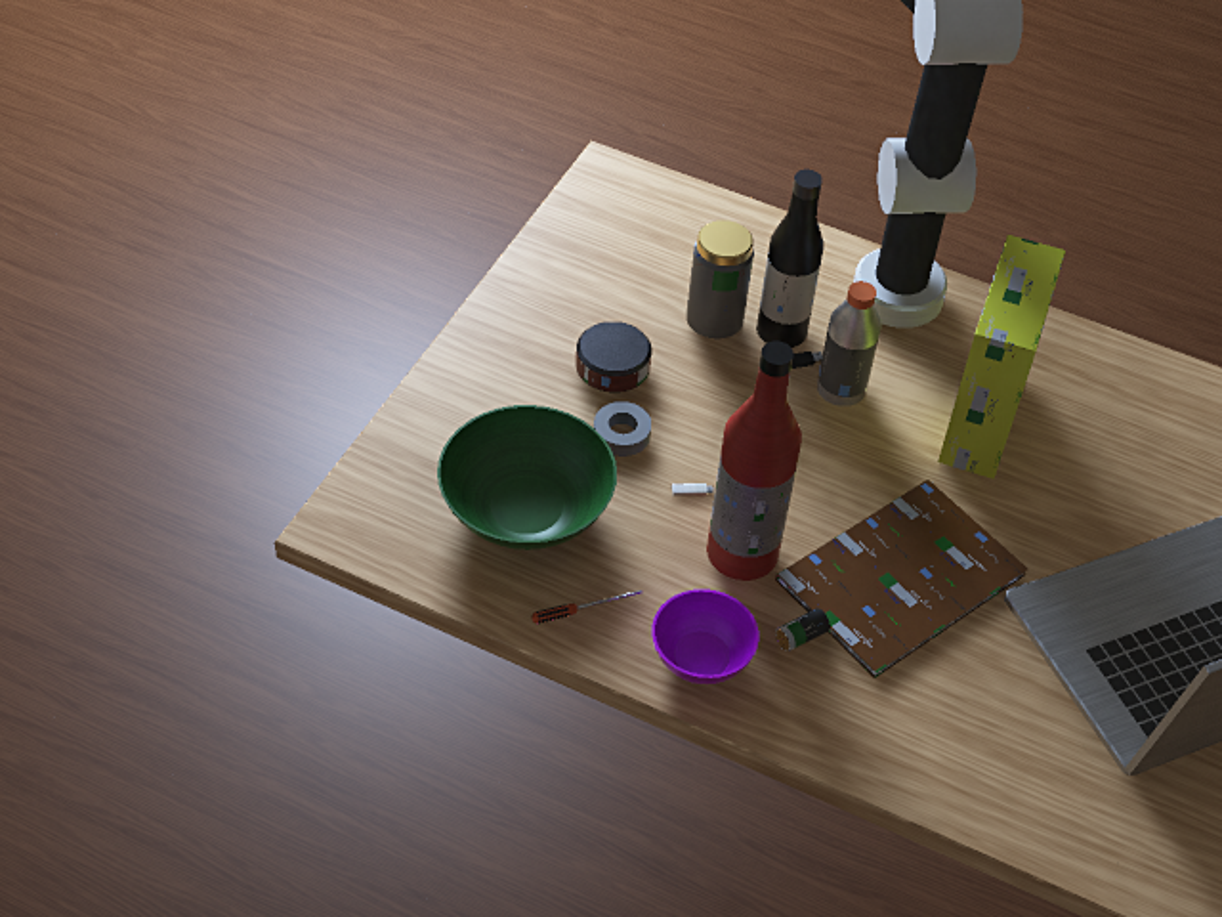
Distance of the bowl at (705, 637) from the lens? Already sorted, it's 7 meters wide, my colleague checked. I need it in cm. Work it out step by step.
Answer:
7 meters can't be right, so I'll go by the picture.
True span ≈ 10.0 cm
Edge pixels: (668, 599), (739, 671)
Span in pixels = sqrt((739 - 668)^2 + (671 - 599)^2) = 101 px
Focal length ≈ 1830 px
Depth = focal length * true span / span in pixels = 1830 * 10.0 / 101 = 181.2 cm
